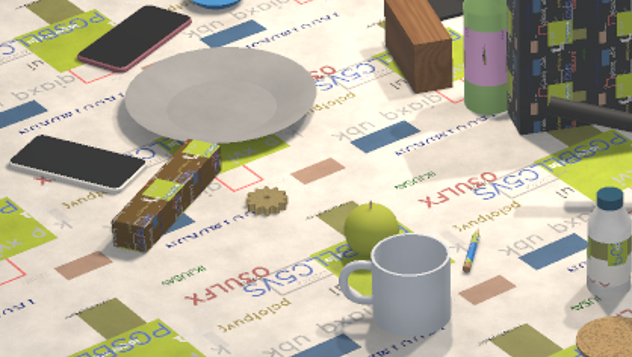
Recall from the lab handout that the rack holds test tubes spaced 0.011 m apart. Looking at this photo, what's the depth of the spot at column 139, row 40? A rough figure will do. The spot at column 139, row 40 is at a depth of 4.2 m.
